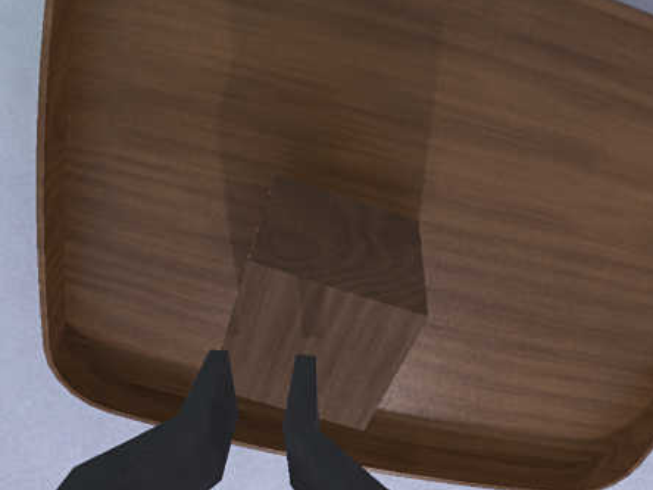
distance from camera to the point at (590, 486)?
The point at (590, 486) sits 22.4 cm from the camera.
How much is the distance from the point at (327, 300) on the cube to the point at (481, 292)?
Going straight from the point at (327, 300) on the cube to the point at (481, 292) covers 6.8 cm.
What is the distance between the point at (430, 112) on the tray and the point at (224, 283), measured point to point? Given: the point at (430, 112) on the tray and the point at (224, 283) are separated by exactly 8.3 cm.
Between the point at (430, 112) on the tray and the point at (224, 283), the distance is 8.3 cm.
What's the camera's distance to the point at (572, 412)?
The depth of the point at (572, 412) is 22 cm.
